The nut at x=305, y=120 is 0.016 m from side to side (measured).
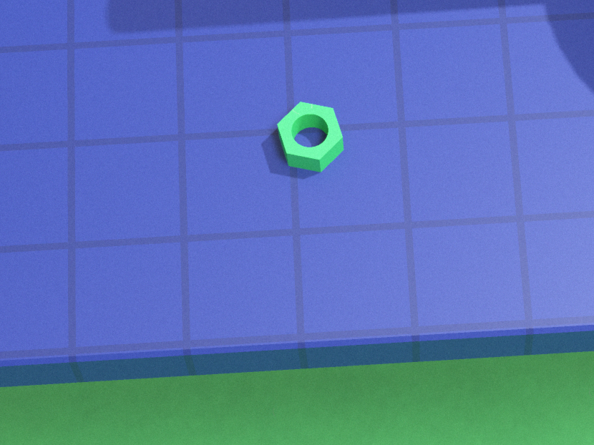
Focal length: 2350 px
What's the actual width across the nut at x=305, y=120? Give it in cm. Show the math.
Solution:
Physical size ≈ 1.6 cm (given)
No estimate is needed, so the answer is 1.6 cm.
